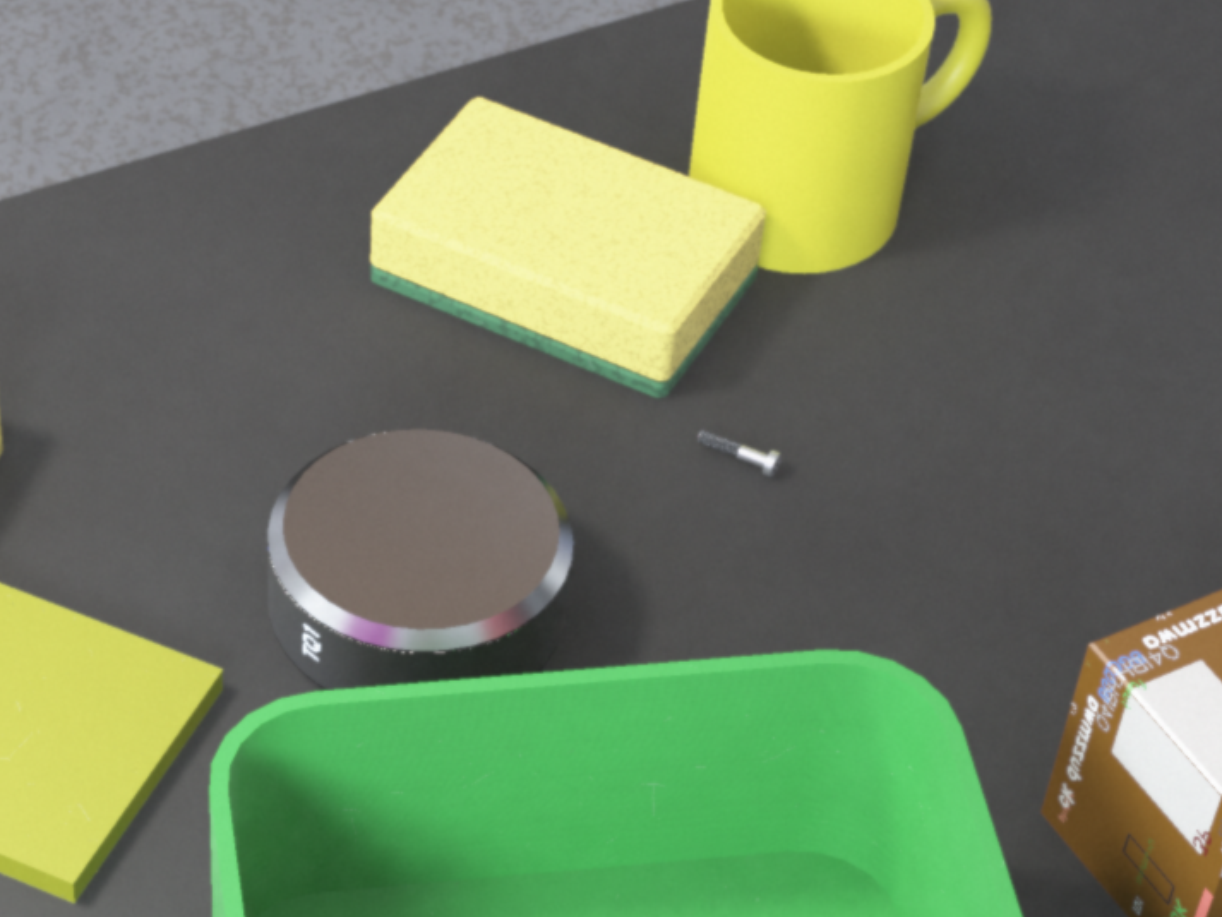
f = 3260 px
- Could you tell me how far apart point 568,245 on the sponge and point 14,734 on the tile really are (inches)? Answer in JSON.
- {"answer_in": 9.4}
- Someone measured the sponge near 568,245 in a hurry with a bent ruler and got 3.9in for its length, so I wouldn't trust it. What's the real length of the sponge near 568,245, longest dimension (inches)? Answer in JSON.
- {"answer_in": 4.3}
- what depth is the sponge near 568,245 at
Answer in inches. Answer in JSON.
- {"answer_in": 39}
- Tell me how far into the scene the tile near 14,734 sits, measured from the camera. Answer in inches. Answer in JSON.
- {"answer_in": 35}
